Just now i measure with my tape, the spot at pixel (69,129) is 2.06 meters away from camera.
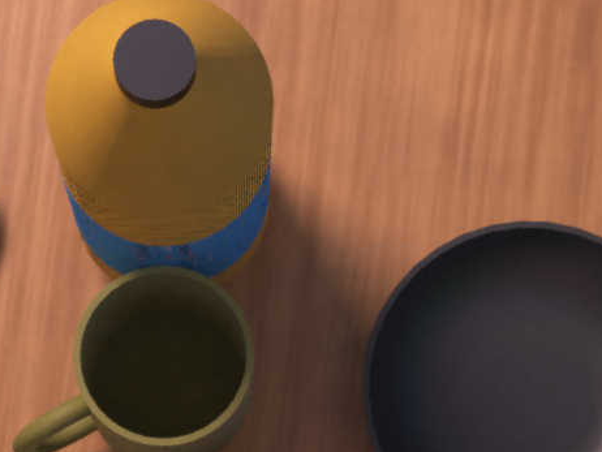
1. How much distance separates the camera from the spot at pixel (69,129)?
2.06 meters
